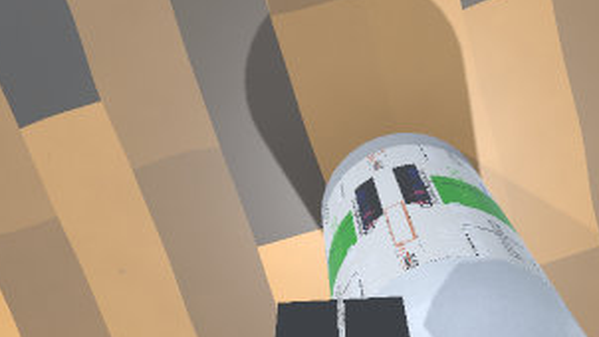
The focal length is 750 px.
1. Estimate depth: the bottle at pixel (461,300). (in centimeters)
19.1 centimeters
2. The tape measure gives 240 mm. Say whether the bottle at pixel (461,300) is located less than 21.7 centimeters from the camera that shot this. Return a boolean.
false
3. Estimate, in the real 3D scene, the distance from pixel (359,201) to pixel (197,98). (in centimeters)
10.2 centimeters
